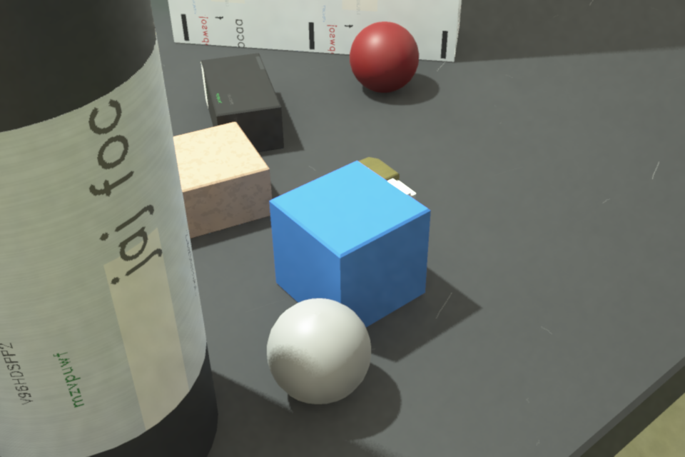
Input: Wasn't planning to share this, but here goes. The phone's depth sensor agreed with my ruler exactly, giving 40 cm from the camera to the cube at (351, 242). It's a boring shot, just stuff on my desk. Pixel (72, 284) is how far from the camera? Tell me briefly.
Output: 26.6 cm.
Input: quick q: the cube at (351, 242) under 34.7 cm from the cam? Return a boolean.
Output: false
